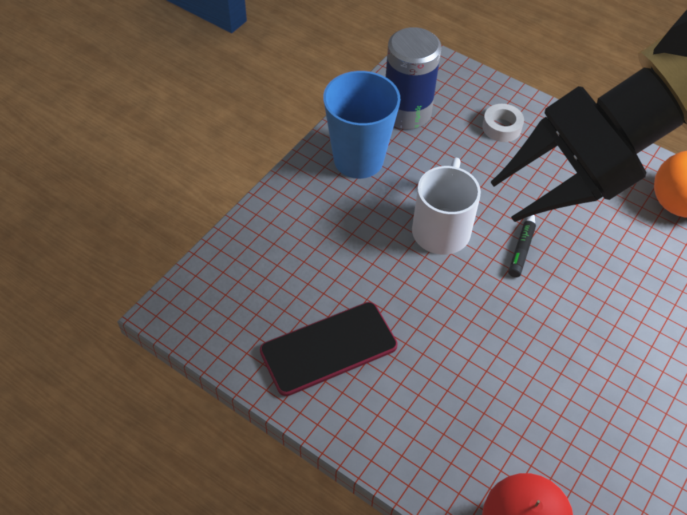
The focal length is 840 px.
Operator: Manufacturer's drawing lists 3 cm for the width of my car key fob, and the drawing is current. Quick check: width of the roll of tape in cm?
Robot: 5.1 cm
